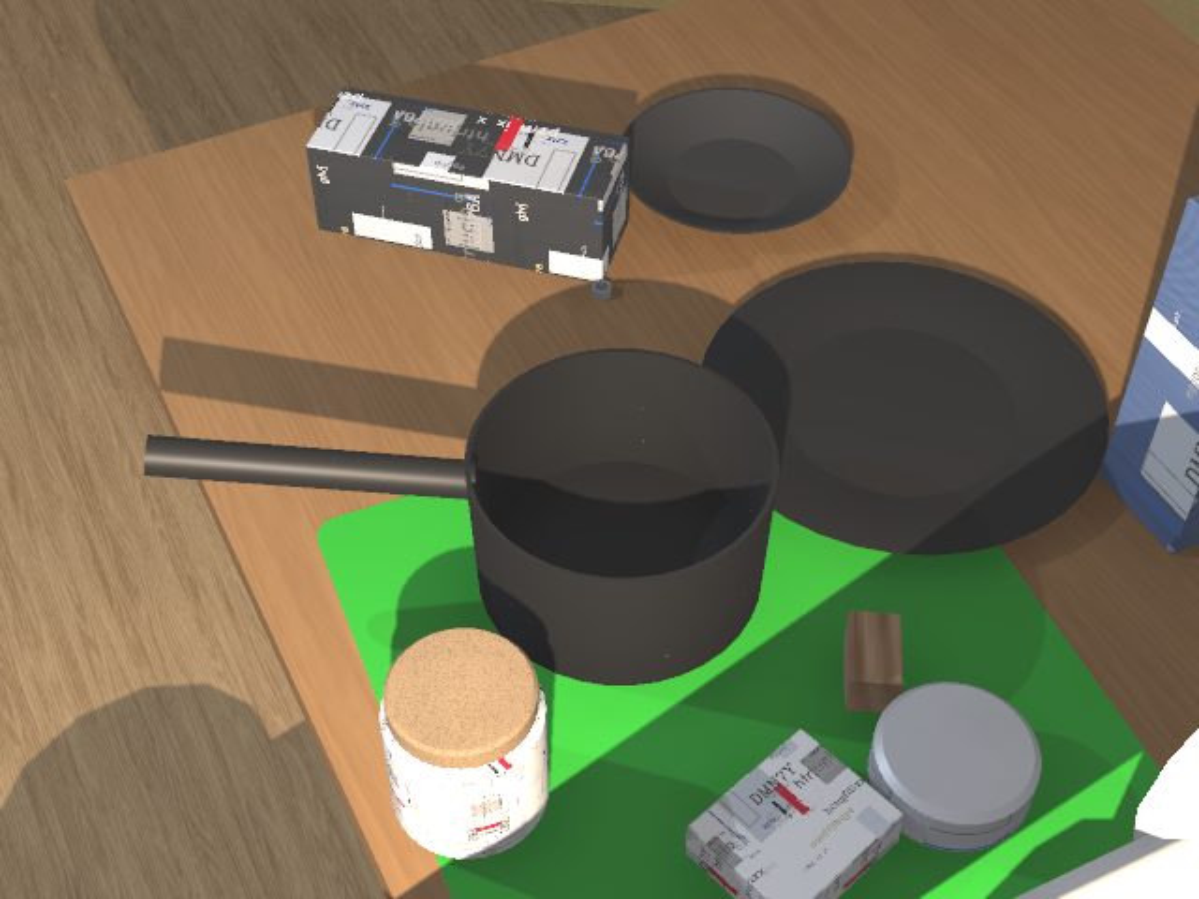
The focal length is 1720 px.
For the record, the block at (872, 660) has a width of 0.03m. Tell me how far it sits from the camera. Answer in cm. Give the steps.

Physical span ≈ 3.0 cm, as given
Edge pixels: (845, 662), (902, 662)
Span in pixels = 902 - 845 = 57 px
Distance = focal length * physical span / span in pixels = 1720 * 3.0 / 57 = 90.5 cm
